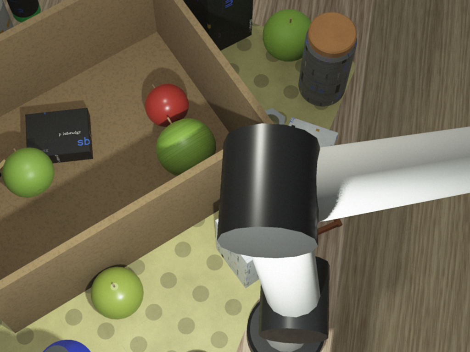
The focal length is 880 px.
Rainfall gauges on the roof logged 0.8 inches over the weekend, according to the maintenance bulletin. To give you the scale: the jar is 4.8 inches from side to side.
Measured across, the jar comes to 4.8 inches.
